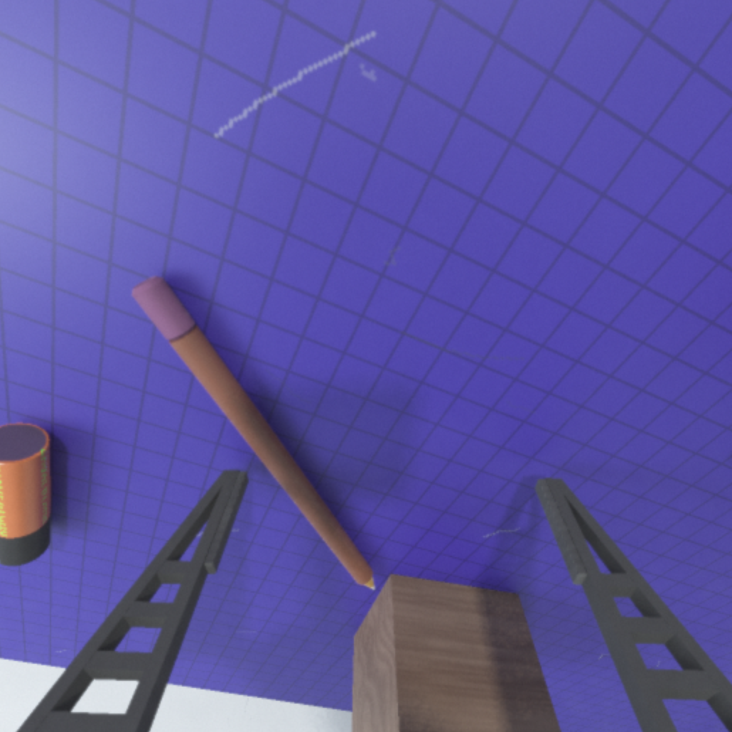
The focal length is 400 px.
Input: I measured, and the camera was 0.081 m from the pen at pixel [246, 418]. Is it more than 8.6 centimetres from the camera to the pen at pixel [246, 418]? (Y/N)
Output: N
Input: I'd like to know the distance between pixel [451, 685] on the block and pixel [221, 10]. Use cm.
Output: 14.3 centimetres
